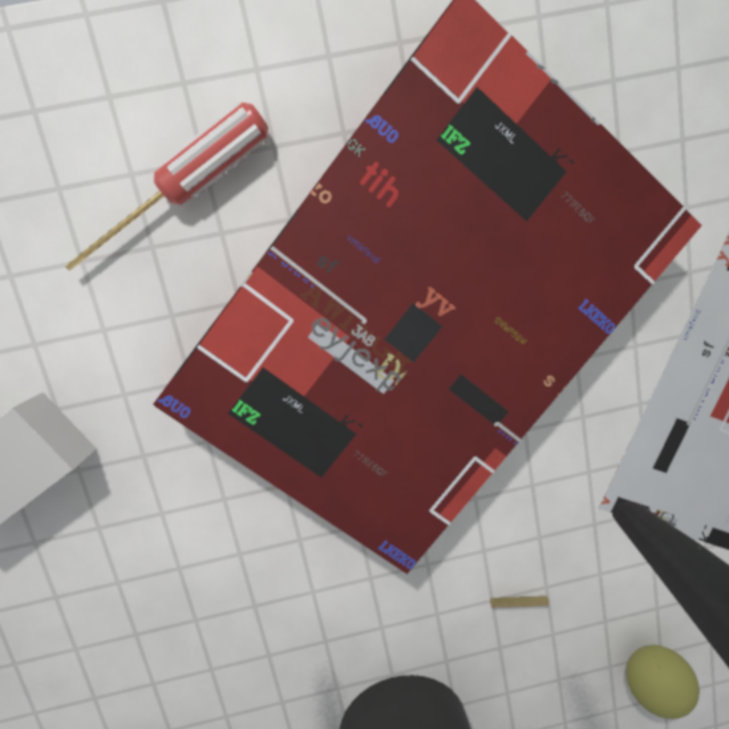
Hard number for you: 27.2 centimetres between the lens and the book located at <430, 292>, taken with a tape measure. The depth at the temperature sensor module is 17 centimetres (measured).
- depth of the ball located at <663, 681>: 34 centimetres.
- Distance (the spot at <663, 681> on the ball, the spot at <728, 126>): 34.8 centimetres.
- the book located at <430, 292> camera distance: 27.2 centimetres.
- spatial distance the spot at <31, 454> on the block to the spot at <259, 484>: 12.3 centimetres.
